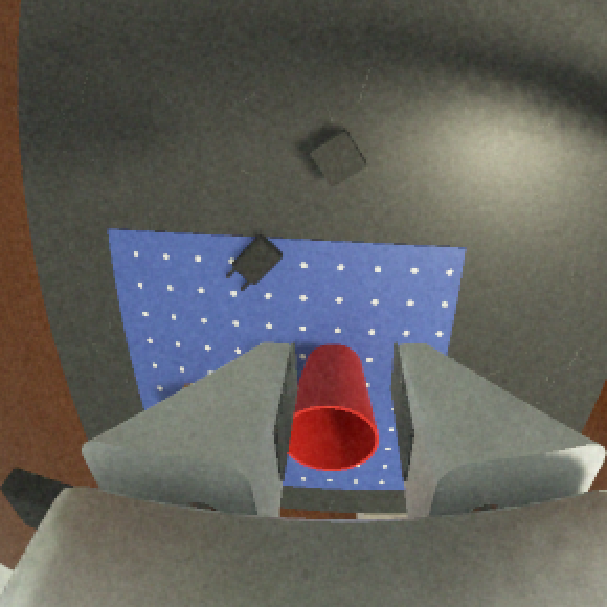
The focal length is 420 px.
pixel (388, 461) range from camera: 53 centimetres
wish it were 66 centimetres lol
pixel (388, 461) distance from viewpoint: 53 centimetres
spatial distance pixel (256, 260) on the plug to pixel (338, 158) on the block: 13 centimetres
